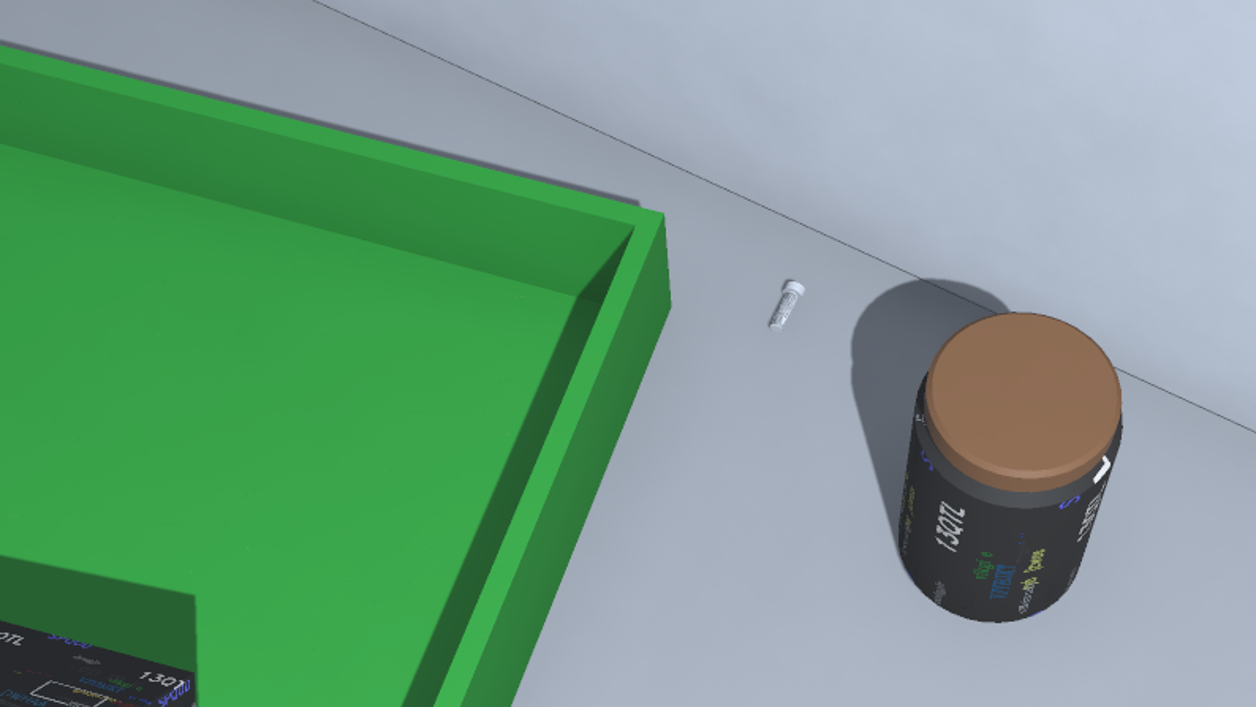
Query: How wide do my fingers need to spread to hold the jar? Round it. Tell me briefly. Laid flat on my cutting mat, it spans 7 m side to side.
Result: That 7 m doesn't fit this picture. I'd estimate 7 cm.
